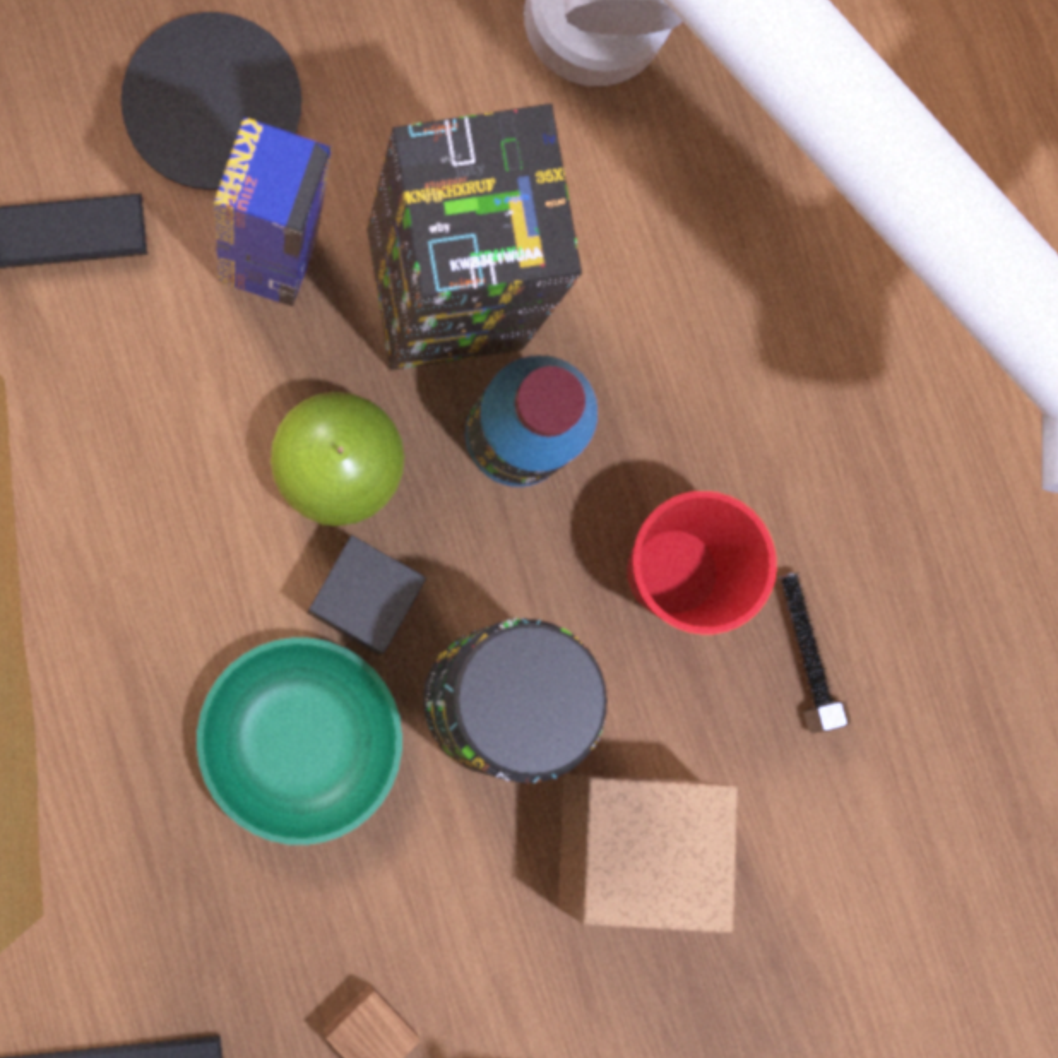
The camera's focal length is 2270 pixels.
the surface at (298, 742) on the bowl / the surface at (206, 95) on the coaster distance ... 0.326 m.
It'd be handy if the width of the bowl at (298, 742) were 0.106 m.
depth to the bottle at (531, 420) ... 1 m.
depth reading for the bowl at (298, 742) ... 1.102 m.
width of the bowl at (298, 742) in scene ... 0.098 m.
